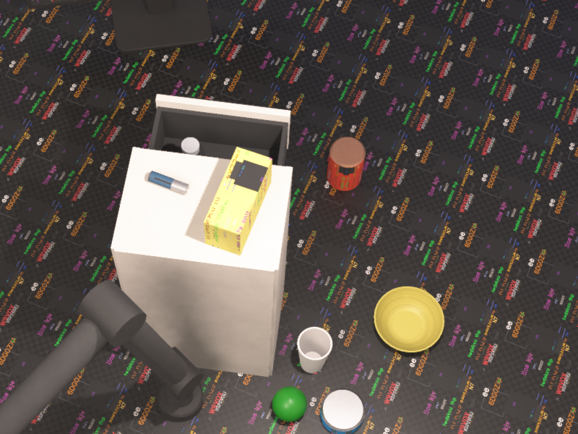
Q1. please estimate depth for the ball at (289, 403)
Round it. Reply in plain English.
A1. The camera sees the ball at (289, 403) at a depth of 2.1 meters.

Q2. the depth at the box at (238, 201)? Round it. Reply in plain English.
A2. The box at (238, 201) sits 1.7 meters from the camera.

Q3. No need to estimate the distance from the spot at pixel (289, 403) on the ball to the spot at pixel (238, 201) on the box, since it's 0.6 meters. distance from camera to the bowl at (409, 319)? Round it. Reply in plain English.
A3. The depth of the bowl at (409, 319) is 2.4 meters.

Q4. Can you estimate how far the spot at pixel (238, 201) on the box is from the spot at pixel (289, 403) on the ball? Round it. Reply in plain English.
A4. Between the spot at pixel (289, 403) on the ball and the spot at pixel (238, 201) on the box, the distance is 0.6 meters.

